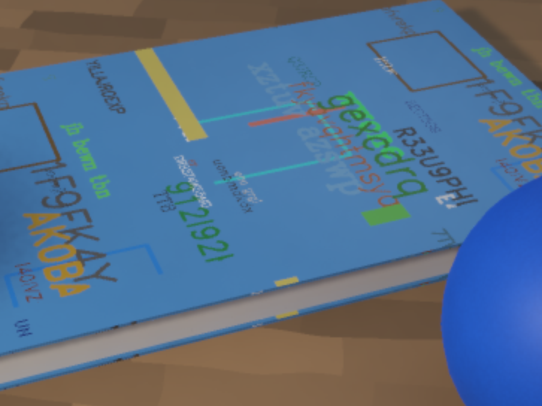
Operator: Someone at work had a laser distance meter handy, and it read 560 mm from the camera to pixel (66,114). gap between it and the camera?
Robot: 560 mm
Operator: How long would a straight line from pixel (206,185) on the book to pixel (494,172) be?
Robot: 120 mm
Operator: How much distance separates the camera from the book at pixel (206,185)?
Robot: 513 mm
